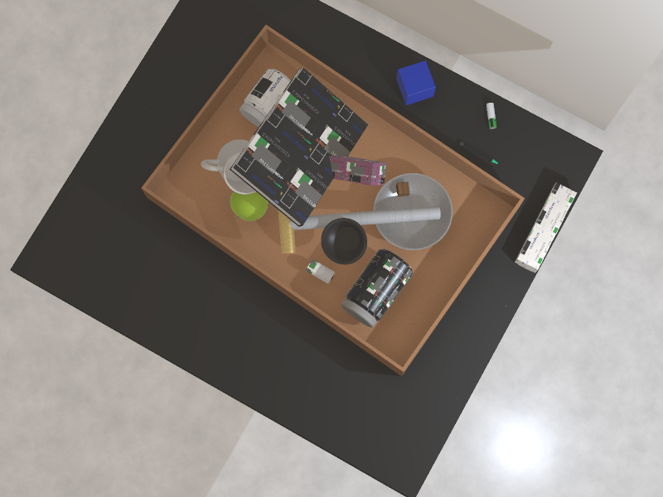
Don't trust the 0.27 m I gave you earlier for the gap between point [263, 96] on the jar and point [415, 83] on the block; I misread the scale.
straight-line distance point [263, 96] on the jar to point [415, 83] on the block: 0.29 m
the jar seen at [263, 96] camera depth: 2.39 m
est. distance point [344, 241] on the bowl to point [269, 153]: 0.22 m
